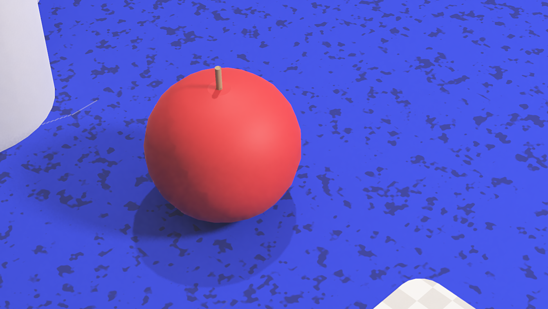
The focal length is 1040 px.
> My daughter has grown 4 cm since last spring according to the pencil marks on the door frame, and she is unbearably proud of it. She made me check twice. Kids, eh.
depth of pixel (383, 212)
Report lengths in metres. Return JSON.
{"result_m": 0.445}
